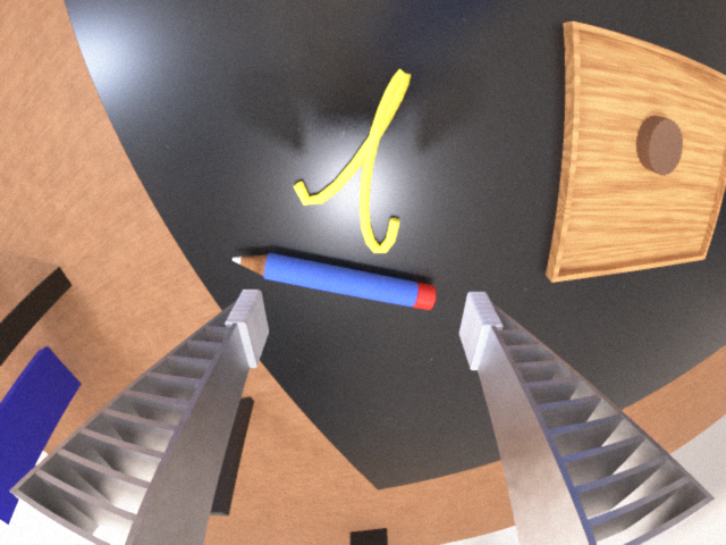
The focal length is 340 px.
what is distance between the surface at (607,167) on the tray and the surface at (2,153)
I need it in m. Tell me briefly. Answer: Close to 1.764 m.
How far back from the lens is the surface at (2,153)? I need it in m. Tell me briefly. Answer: Looks like 0.723 m.
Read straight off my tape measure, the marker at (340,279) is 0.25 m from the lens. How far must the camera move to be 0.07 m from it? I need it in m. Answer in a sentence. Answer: That comes to 0.18 m.
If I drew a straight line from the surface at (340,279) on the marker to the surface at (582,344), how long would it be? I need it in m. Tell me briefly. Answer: 0.291 m
